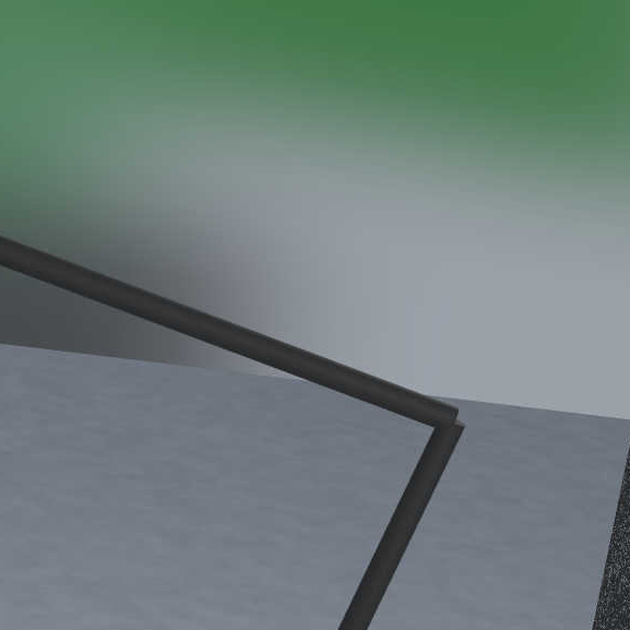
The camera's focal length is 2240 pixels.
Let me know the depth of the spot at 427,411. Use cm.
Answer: 97.8 centimetres
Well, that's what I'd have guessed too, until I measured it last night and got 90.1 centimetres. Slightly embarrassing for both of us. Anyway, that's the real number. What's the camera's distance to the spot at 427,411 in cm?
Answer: 90.1 centimetres
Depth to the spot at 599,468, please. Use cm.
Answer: 474.9 centimetres
